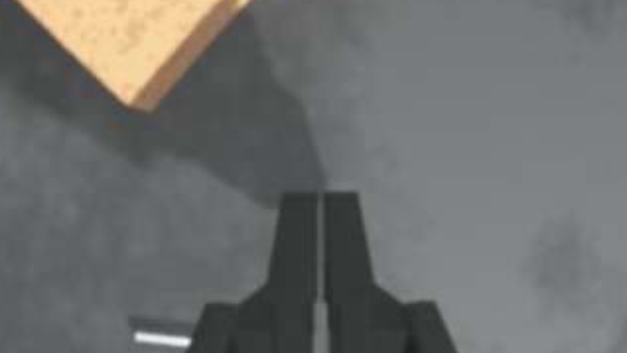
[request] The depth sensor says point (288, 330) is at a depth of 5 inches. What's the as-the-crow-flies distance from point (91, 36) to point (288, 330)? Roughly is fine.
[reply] 4 inches
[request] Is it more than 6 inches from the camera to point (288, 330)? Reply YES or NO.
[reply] NO
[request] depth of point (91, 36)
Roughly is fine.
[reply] 6 inches
